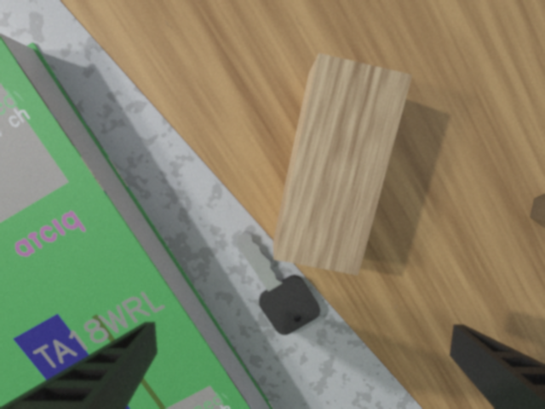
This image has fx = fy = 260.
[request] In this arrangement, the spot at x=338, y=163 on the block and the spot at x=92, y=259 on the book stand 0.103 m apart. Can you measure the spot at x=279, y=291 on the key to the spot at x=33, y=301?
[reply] It comes to 0.102 m.
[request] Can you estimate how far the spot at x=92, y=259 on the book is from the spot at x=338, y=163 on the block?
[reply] Based on your figure, 0.103 m.
